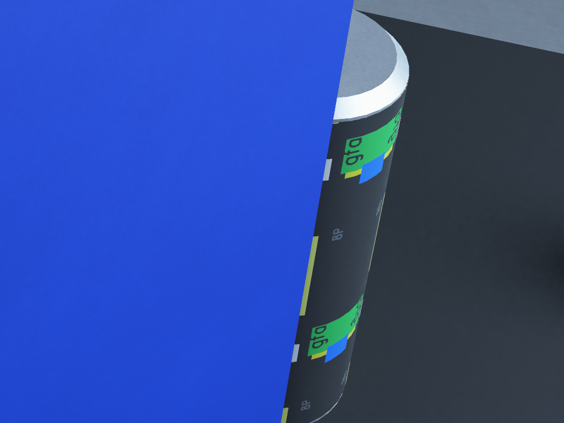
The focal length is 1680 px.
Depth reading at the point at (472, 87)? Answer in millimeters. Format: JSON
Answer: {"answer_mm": 680}
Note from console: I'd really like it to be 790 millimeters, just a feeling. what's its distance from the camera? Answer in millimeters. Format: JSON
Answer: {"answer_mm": 680}
